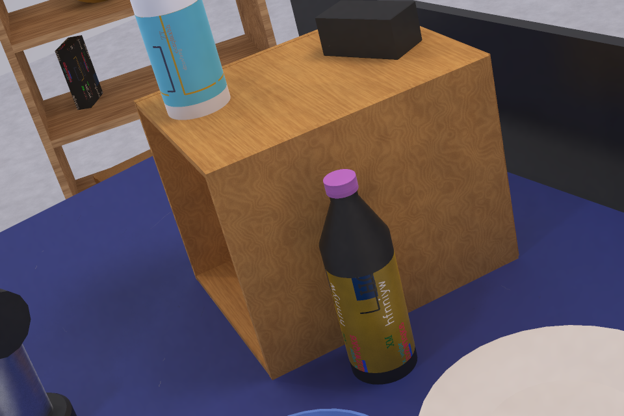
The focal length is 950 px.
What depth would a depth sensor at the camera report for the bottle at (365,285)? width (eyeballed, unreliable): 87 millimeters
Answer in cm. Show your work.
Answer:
Real size ≈ 6.6 cm
Edge pixels: (329, 285), (397, 267)
Size in pixels = sqrt((397 - 329)^2 + (285 - 267)^2) = 70 px
Distance from the camera = focal length * real size / size in pixels = 950 * 6.6 / 70 = 89.6 cm
